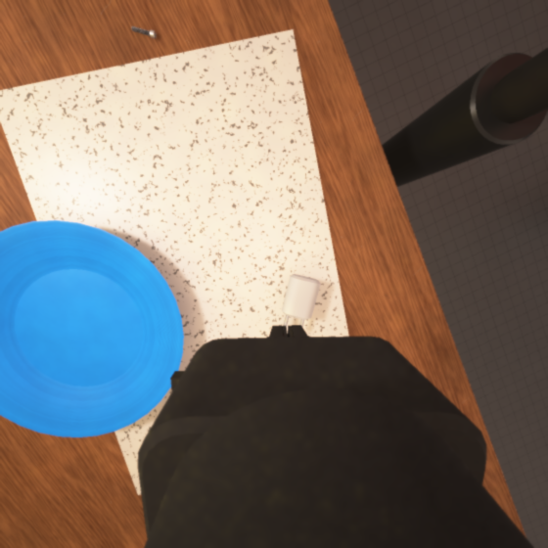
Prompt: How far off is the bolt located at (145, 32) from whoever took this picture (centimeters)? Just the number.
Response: 24.7

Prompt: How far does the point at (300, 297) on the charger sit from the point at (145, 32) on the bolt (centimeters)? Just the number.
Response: 31.6

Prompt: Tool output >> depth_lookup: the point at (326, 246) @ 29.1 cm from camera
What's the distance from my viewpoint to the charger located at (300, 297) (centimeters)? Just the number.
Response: 27.3

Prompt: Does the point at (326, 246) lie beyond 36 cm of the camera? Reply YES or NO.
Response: NO

